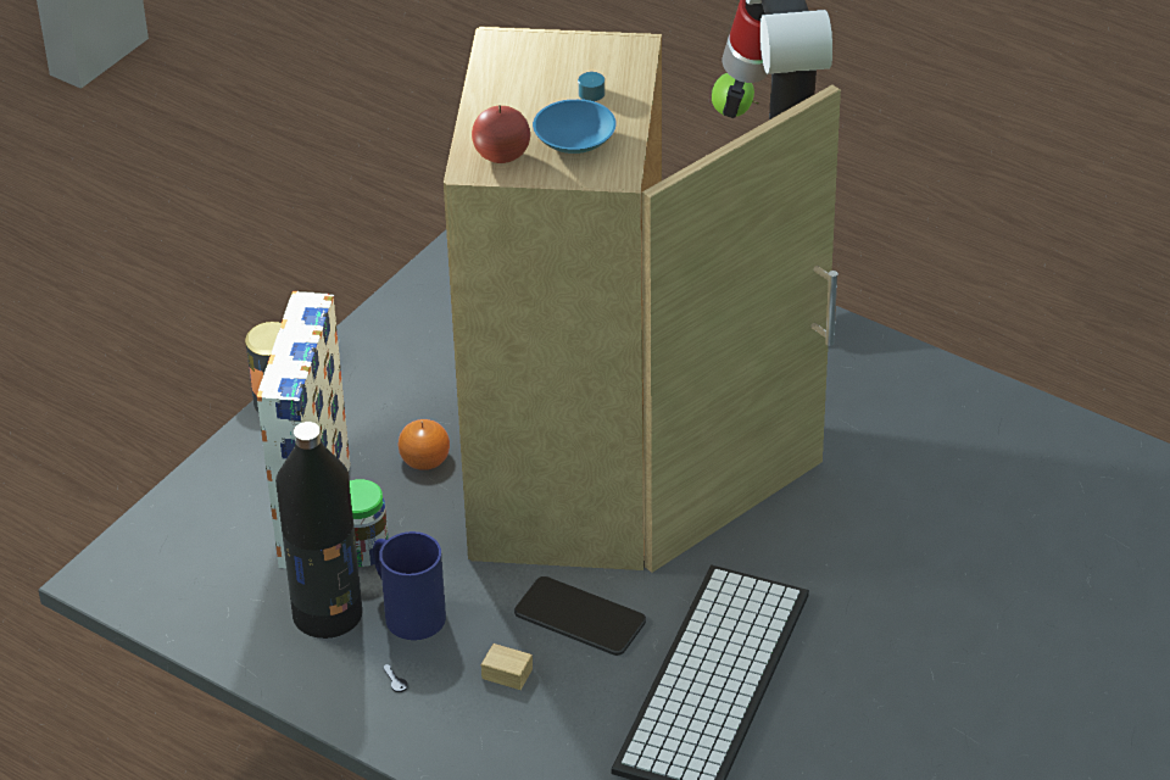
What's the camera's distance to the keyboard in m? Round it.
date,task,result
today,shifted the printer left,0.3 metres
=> ~3.5 metres
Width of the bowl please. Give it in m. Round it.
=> ~0.1 metres
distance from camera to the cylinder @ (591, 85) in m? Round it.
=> ~3.4 metres
